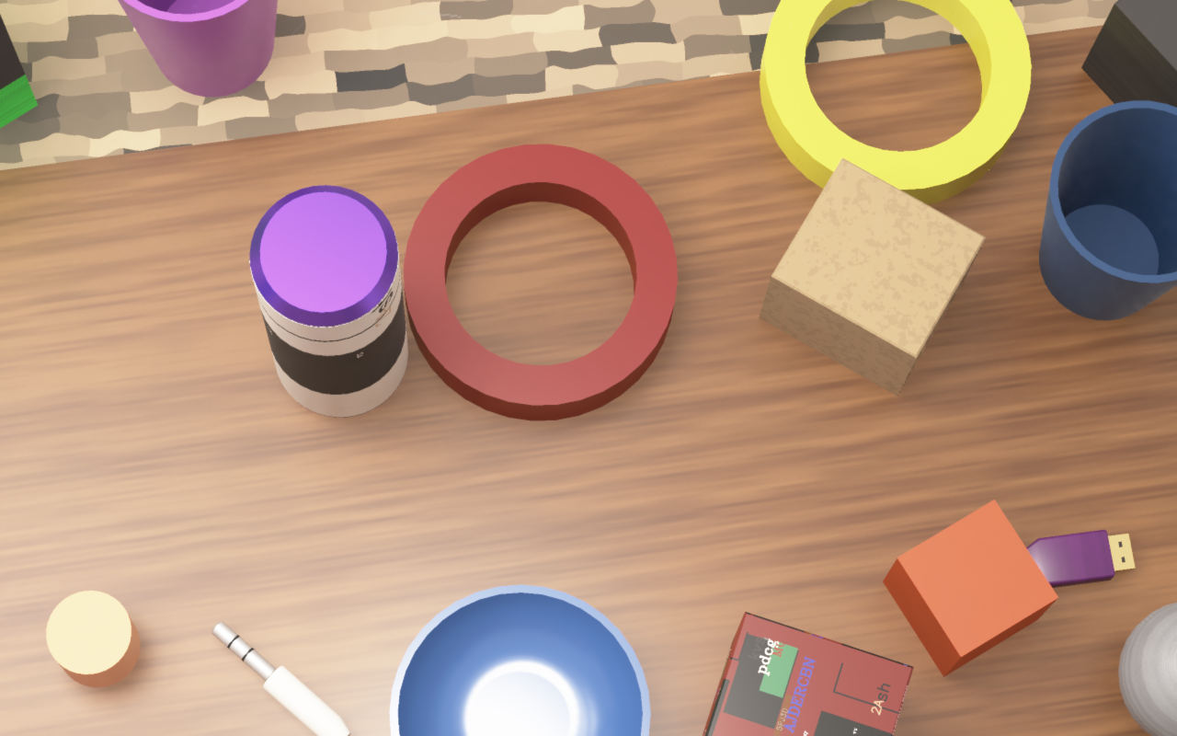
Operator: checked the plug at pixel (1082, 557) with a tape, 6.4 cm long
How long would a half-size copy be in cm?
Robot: That would be 3.2 cm.
